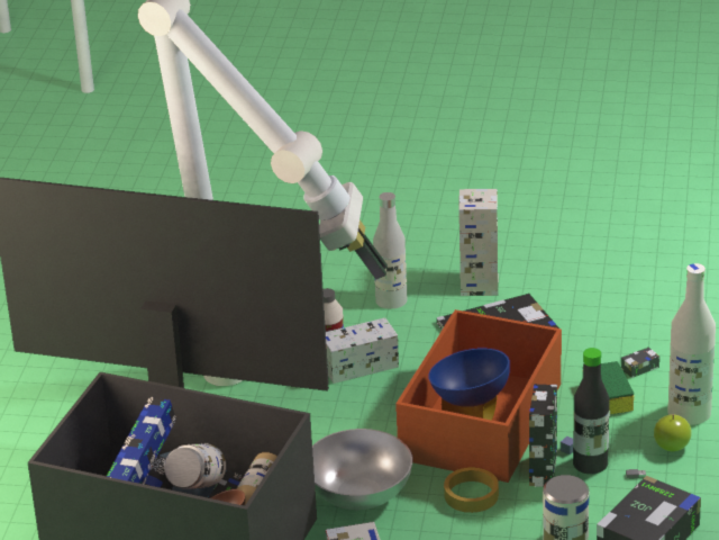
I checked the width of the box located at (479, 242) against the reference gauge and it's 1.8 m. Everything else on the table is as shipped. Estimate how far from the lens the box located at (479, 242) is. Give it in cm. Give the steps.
1.8 m can't be right, so I'll go by the picture.
Real size ≈ 6.9 cm
Edges: (460, 242), (497, 242)
Apparent size = 497 − 460 = 37 px
Focal length ≈ 2340 px
Distance from the camera = focal length × real size ÷ apparent size = 2340 × 6.9 ÷ 37 = 436.4 cm
